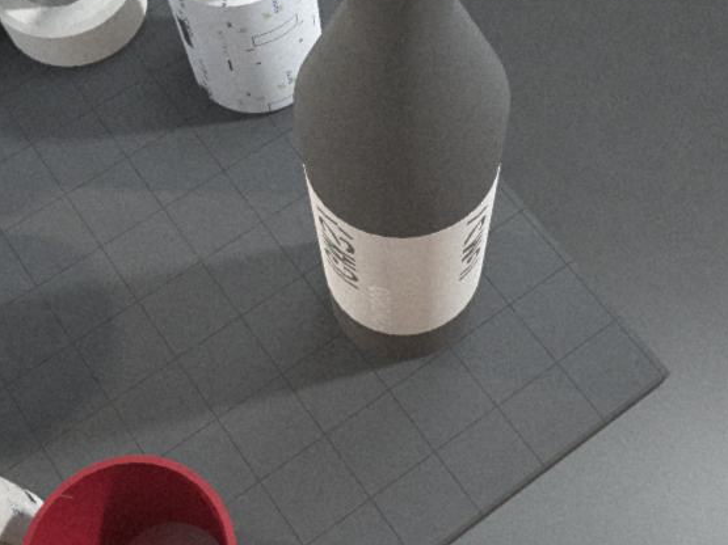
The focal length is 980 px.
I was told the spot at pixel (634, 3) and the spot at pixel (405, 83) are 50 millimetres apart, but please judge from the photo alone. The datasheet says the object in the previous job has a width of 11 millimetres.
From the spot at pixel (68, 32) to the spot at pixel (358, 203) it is 280 millimetres.
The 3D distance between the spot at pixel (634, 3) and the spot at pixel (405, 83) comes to 1404 millimetres.
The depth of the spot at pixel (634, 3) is 1584 millimetres.
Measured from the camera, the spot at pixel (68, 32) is 548 millimetres away.
